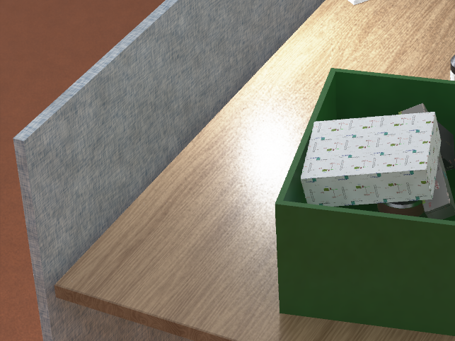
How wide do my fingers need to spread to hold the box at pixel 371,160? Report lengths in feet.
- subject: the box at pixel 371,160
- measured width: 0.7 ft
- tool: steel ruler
0.7
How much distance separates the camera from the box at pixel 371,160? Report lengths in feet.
8.7
